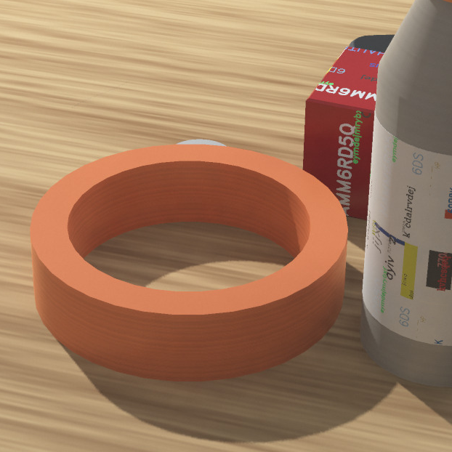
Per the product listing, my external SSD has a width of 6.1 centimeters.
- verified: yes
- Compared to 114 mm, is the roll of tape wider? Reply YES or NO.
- NO
